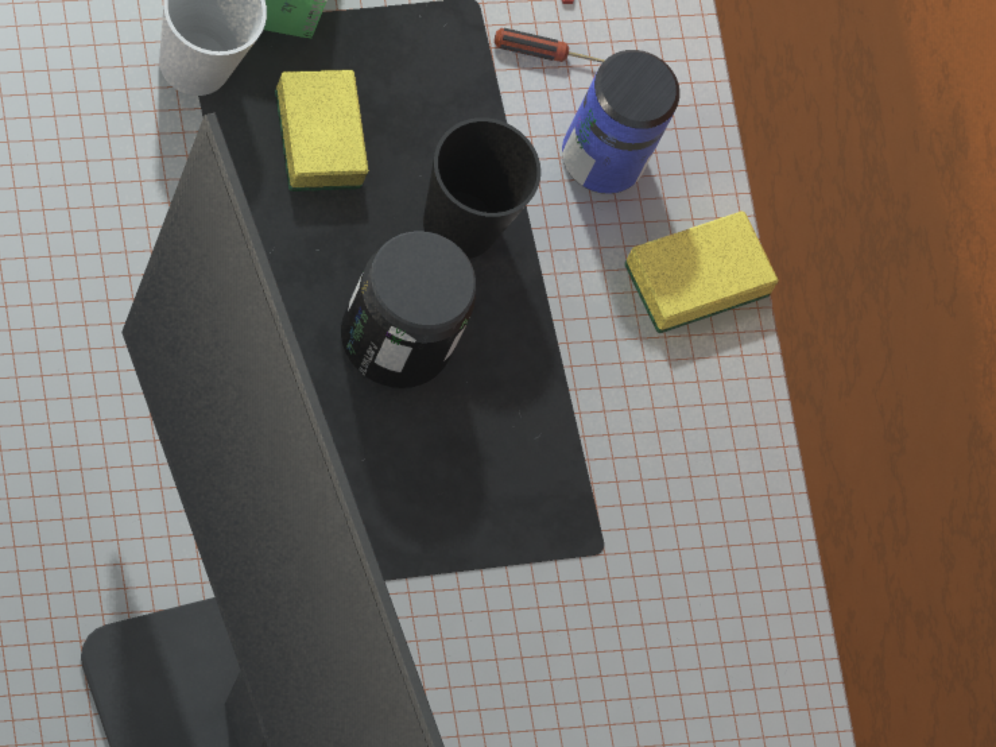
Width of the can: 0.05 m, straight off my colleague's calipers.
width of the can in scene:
0.05 m
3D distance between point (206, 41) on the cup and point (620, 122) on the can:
0.25 m
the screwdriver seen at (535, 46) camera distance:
3.89 m
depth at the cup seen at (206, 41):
3.86 m
